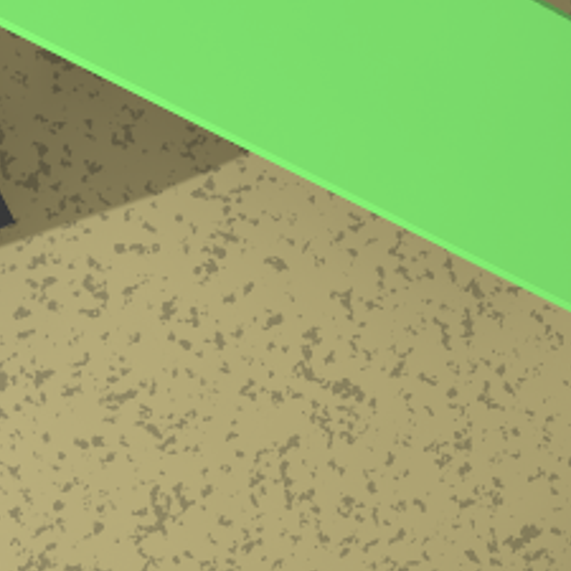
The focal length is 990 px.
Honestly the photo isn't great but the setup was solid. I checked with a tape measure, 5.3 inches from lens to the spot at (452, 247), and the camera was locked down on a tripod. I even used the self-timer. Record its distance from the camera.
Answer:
5.3 inches.
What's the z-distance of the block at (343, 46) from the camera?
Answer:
5.1 inches.
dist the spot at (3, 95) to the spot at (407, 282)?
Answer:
Straight line: 3.2 inches.
